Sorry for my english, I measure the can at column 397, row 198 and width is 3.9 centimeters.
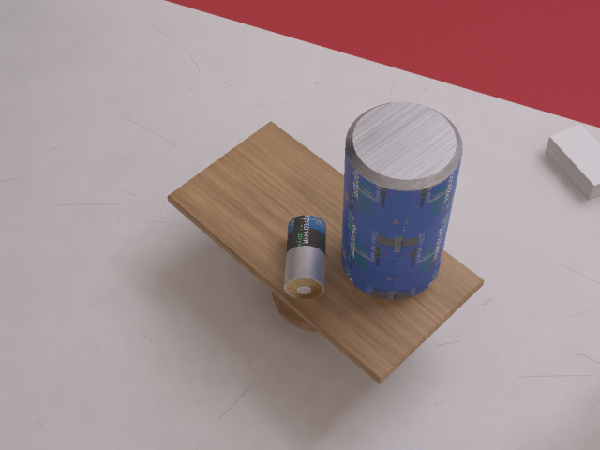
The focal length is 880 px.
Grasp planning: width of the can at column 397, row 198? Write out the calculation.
Physical size ~ 3.9 cm (given)
No estimate is needed, so the answer is 3.9 cm.
